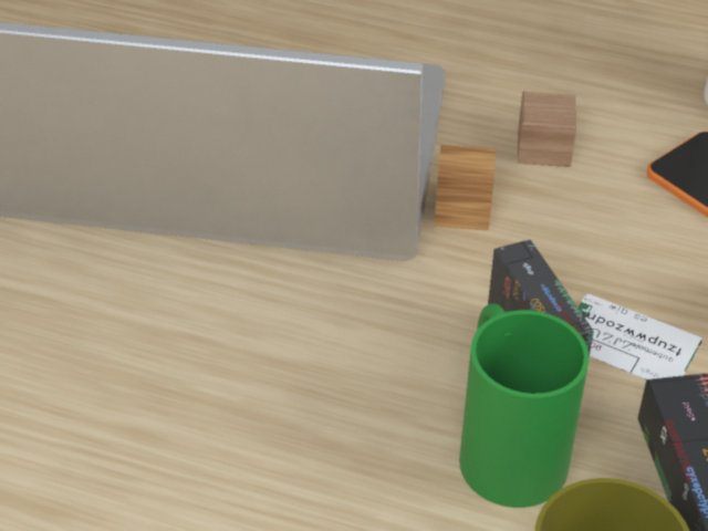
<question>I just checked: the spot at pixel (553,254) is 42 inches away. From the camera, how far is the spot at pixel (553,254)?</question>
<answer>No need to estimate: it's 42 inches.</answer>
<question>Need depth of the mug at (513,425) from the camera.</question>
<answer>It's 33.6 inches away.</answer>
